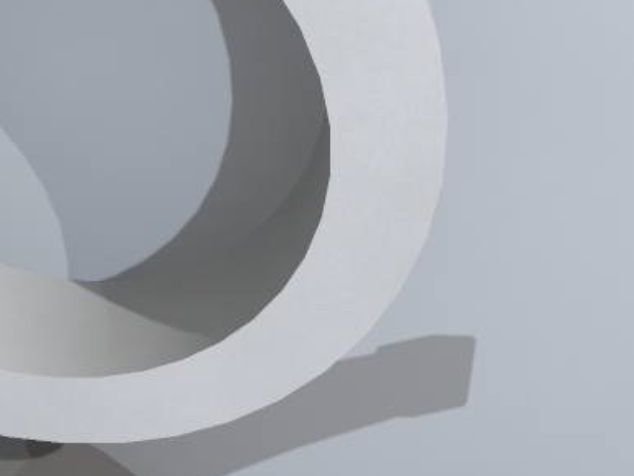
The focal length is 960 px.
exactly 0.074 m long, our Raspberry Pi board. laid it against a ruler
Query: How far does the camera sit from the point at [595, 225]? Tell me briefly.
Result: It's roughly 0.155 m from the lens.
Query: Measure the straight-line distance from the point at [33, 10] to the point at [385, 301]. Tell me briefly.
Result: About 0.064 m.
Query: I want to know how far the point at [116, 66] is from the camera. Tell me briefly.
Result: 0.14 m.
